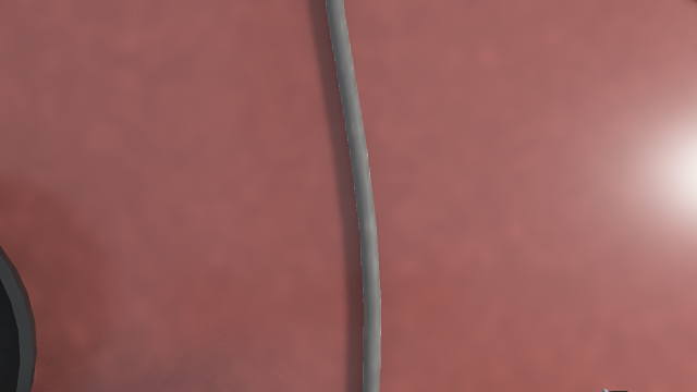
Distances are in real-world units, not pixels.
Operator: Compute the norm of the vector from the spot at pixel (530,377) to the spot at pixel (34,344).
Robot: 14.8 centimeters
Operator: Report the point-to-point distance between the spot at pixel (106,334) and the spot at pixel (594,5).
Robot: 18.6 centimeters
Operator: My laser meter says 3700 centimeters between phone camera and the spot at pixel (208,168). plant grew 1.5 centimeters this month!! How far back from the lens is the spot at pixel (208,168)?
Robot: I think there's been a mix-up: it looks like 16.4 centimeters, not 3700 centimeters.
